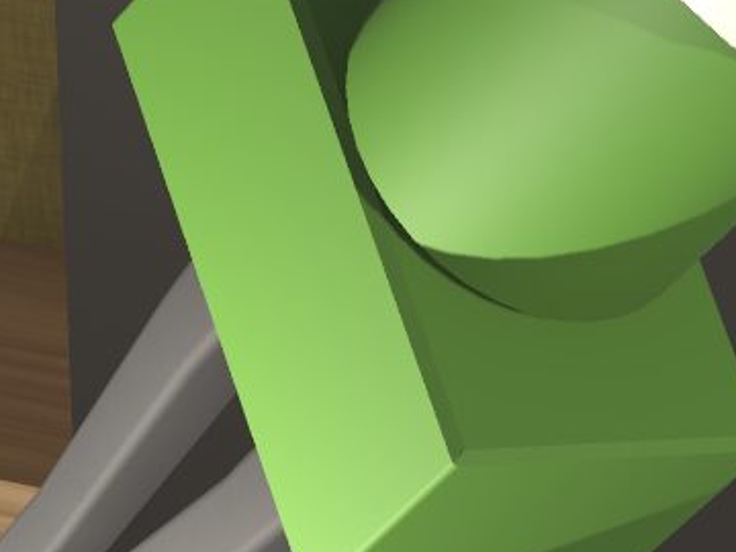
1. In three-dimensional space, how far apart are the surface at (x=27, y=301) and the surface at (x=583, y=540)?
1745 millimetres
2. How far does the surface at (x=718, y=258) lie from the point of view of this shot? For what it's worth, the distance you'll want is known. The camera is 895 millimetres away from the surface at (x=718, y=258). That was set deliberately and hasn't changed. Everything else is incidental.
895 millimetres
